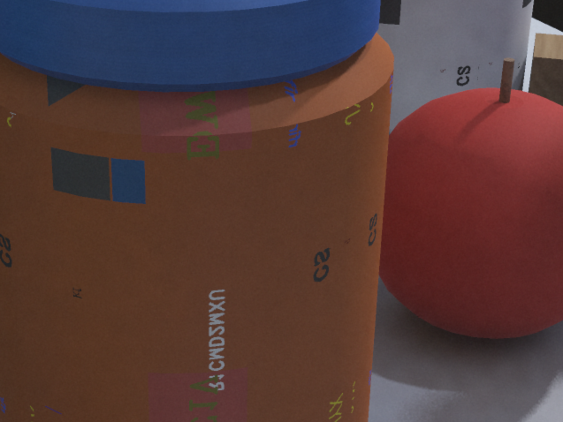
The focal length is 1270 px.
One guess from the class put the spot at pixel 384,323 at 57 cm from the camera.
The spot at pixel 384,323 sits 31.7 cm from the camera.
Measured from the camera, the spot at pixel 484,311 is 28.8 cm away.
